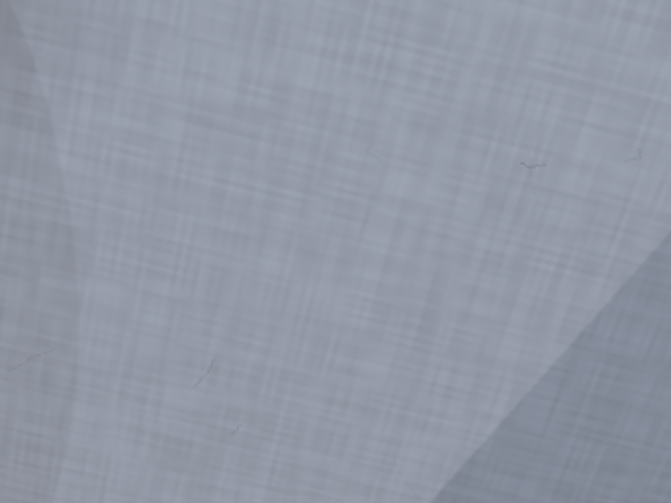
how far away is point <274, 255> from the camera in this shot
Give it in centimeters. 27 cm
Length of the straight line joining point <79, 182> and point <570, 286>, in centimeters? 13 cm
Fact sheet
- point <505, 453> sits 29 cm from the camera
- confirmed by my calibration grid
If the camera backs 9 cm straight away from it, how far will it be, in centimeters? 38 cm
